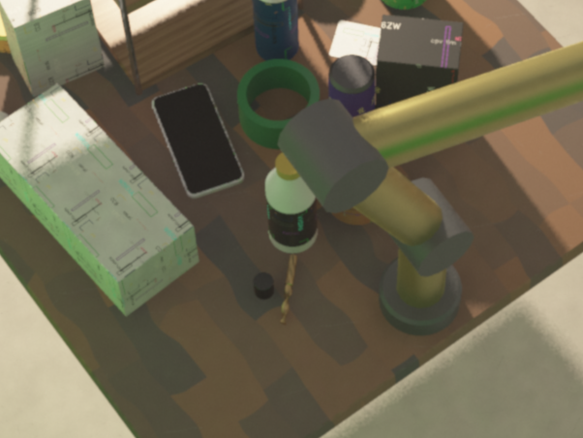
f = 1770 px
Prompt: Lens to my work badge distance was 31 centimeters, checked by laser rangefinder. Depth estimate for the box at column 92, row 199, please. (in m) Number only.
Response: 1.97

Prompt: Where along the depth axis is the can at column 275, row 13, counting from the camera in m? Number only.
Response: 2.05

